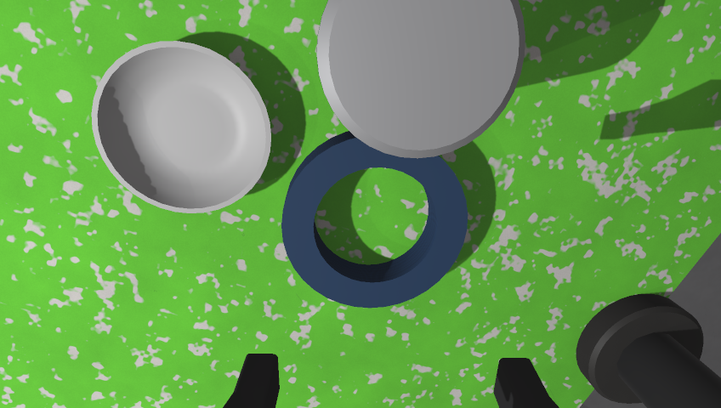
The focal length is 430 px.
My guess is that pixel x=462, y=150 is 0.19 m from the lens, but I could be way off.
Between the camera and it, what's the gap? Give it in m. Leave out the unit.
0.275
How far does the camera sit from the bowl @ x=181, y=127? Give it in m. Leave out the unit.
0.251
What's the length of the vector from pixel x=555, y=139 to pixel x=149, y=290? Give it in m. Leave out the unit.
0.286
